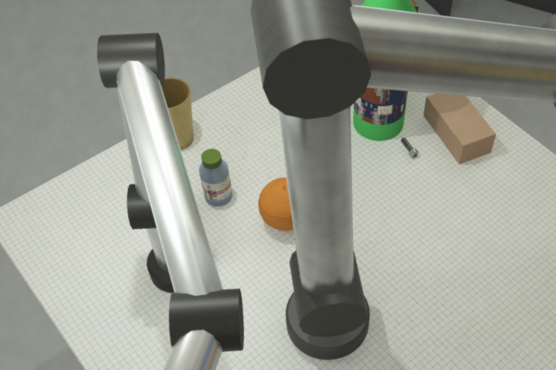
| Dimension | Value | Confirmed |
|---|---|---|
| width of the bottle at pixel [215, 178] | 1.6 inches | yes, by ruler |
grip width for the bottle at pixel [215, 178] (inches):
1.6
